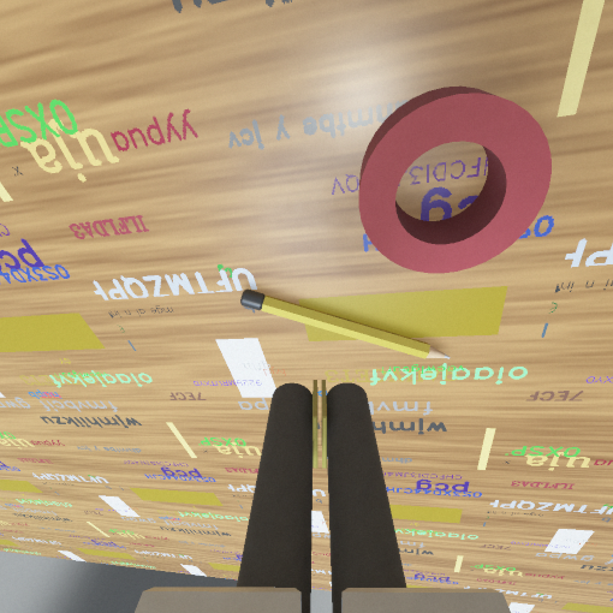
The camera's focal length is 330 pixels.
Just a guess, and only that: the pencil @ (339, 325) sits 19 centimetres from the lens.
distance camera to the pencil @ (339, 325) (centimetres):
15.4
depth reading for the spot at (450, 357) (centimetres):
16.6
